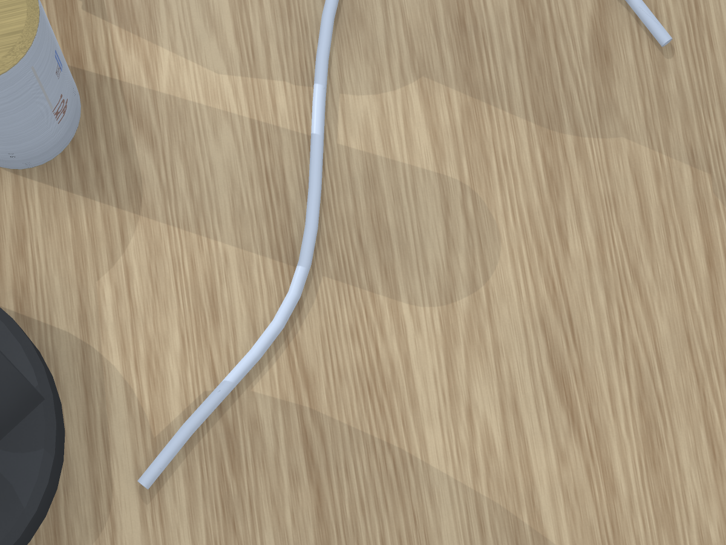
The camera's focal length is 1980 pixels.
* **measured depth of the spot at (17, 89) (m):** 0.756
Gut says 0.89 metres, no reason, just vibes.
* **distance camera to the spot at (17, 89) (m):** 0.756
